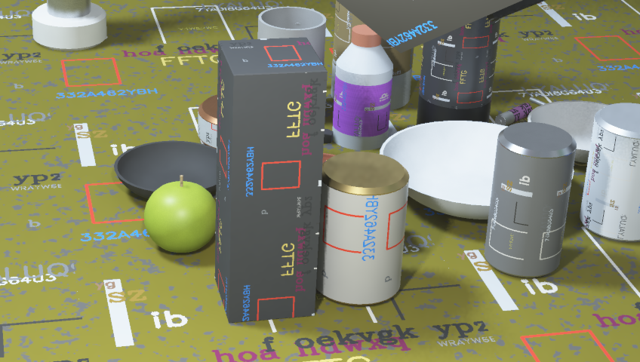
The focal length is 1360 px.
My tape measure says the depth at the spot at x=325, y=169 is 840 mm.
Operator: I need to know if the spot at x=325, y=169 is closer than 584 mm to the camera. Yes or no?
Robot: No
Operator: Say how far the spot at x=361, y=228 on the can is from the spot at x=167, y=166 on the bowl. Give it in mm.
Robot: It comes to 232 mm.
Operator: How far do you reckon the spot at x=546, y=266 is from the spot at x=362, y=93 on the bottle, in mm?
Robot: Straight line: 224 mm.
